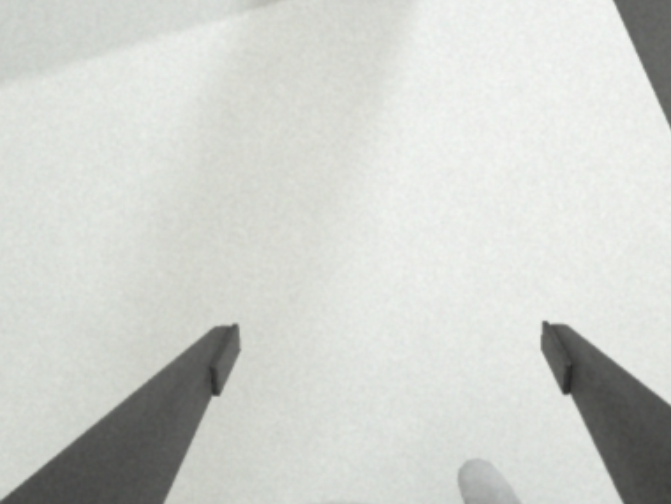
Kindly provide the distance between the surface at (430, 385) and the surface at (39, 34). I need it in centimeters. 15.9
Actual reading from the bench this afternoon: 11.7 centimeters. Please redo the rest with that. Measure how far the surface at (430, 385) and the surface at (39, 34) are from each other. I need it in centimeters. 11.7
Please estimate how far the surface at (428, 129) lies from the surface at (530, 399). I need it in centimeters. 6.4
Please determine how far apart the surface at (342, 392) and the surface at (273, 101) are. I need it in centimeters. 6.6
